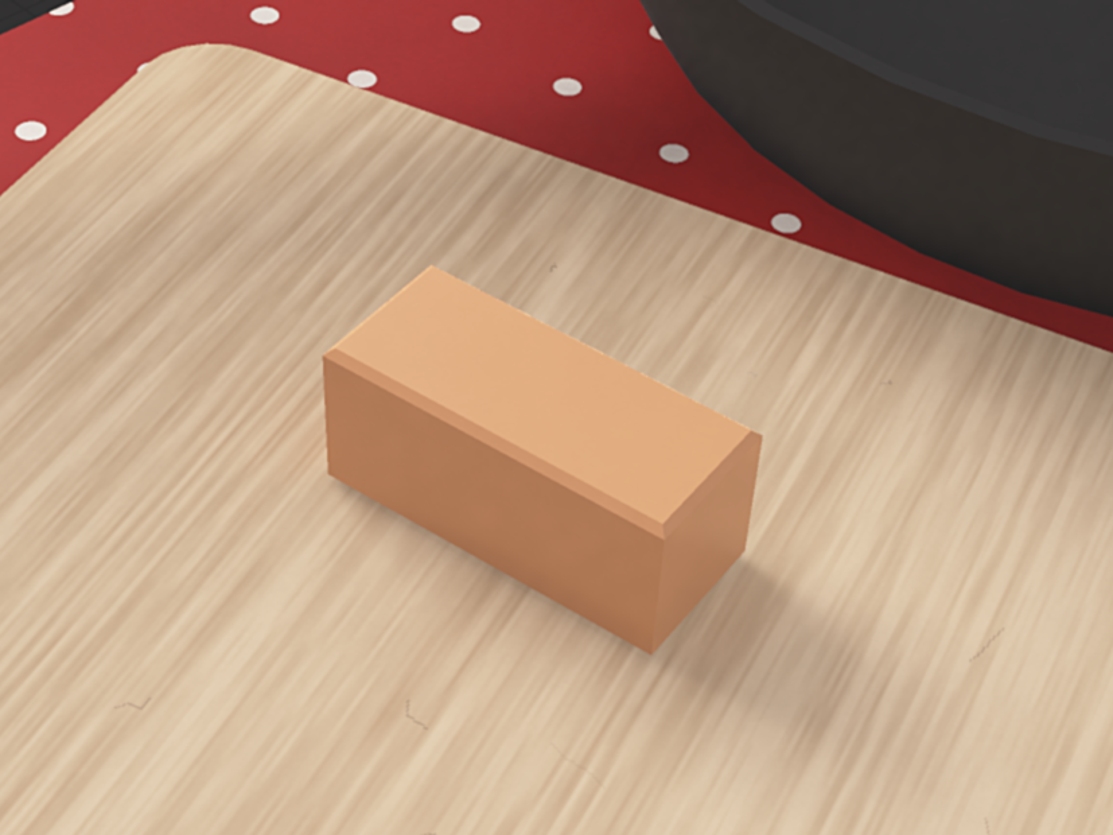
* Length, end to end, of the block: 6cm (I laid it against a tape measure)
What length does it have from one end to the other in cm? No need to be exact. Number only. 6
